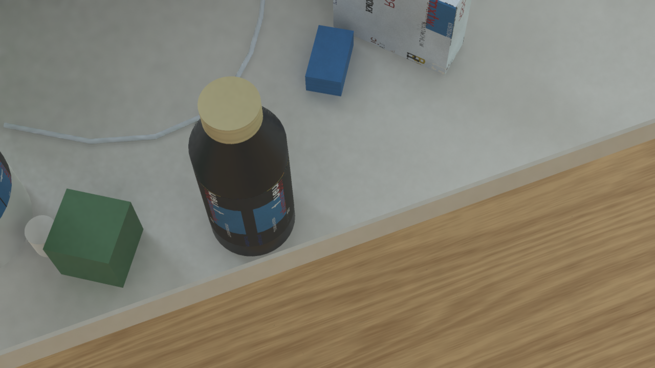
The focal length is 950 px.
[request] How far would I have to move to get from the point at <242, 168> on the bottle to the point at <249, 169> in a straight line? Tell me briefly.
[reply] Around 0.4 cm.
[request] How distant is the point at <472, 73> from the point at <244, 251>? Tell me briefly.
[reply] roughly 18.9 cm
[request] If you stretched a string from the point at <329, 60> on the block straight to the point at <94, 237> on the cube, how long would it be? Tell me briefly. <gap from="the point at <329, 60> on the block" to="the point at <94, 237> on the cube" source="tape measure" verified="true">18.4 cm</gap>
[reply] 18.4 cm
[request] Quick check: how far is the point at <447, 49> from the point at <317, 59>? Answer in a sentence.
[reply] I get 8.2 cm.
